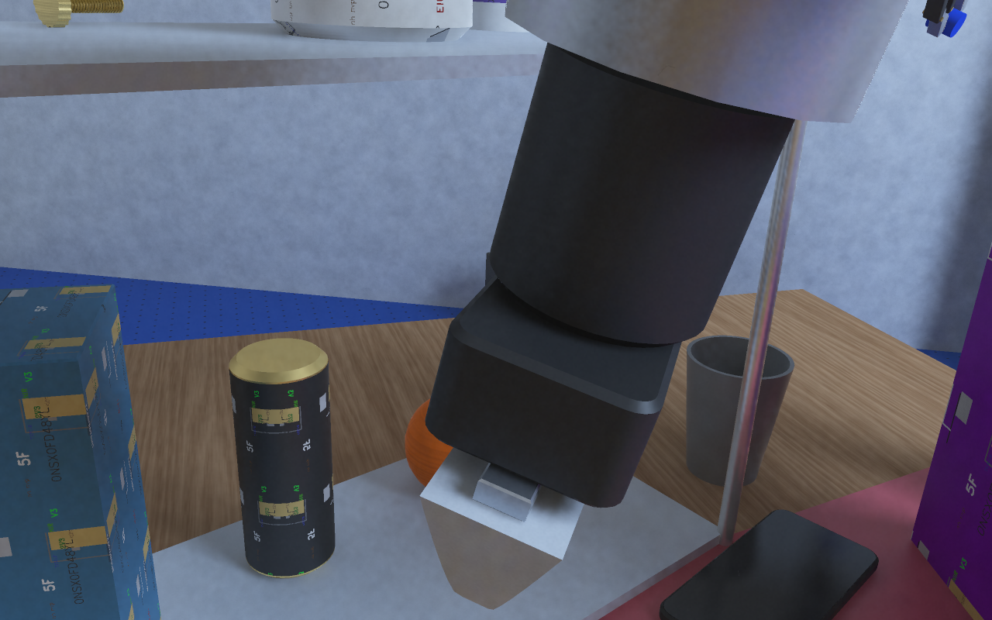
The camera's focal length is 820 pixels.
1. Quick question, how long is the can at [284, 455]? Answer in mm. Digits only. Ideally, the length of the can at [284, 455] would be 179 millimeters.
139
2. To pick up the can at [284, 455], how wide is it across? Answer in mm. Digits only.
51
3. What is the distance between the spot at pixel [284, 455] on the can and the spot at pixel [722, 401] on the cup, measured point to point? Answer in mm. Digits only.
303
